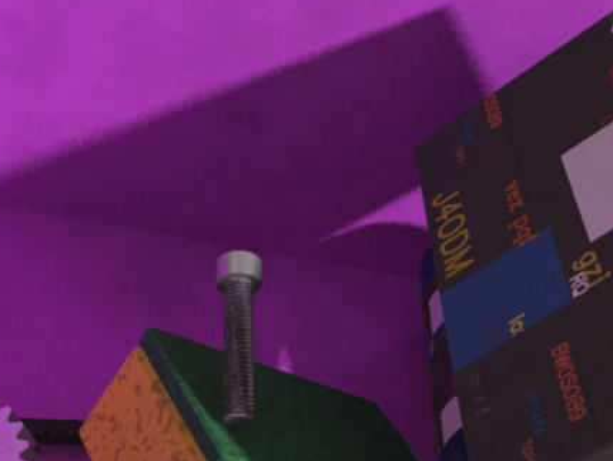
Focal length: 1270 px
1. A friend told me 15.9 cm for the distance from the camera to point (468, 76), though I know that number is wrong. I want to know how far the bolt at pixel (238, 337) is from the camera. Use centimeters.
The bolt at pixel (238, 337) sits about 33.8 centimeters away.
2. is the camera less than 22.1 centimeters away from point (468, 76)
No
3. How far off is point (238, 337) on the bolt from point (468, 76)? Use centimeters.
They're about 15.1 centimeters apart.
